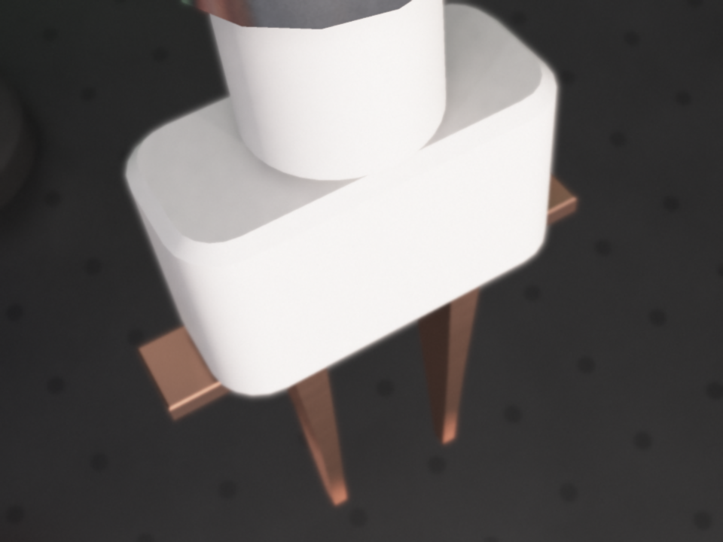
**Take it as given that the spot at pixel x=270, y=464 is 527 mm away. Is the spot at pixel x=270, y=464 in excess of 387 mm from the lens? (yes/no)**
yes

